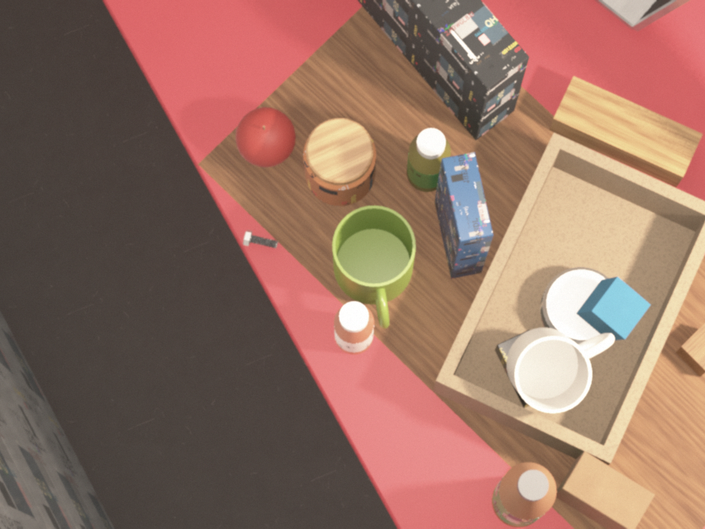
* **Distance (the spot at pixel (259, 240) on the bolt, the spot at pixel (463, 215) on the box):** 0.27 m.
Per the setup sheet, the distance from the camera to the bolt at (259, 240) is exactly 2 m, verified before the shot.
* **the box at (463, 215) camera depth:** 1.83 m.
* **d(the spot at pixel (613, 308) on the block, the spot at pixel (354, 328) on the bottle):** 0.27 m.
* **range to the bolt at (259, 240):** 2 m.
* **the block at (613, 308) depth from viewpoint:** 1.9 m.
